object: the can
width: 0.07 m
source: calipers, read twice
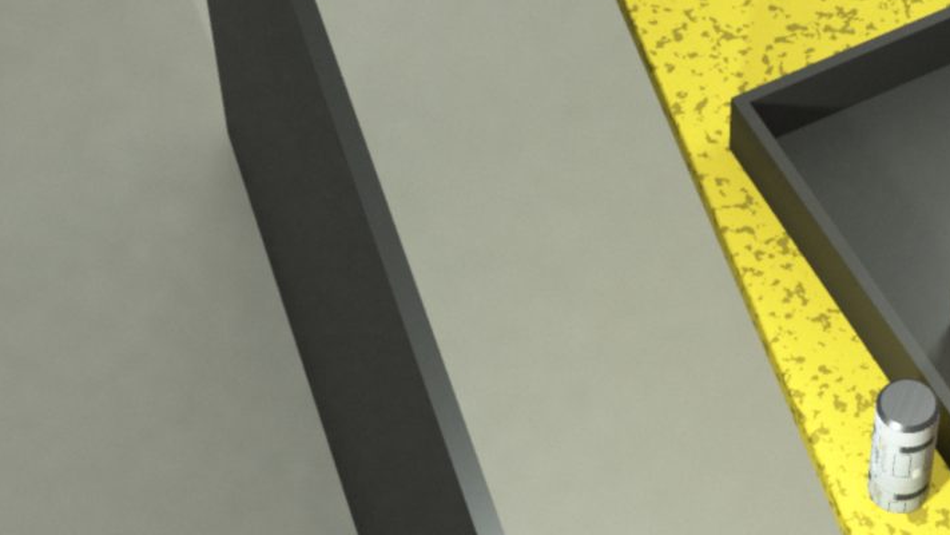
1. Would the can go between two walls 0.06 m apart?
no
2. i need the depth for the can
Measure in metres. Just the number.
3.67
